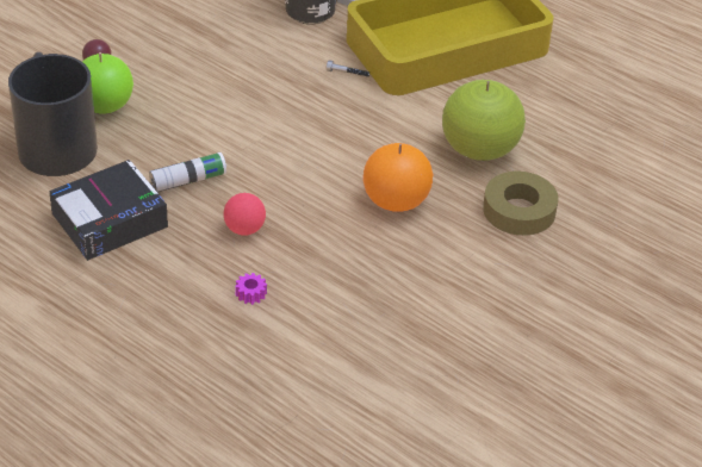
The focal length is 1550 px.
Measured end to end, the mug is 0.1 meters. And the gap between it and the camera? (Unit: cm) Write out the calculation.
Actual size = 10.0 cm (as stated)
Edge pixels: (47, 54), (58, 175)
Size in the image = √((58 - 47)² + (175 - 54)²) = 121 px
Depth = focal length · actual size / size in the image = 1550 · 10.0 / 121 = 128.1 cm
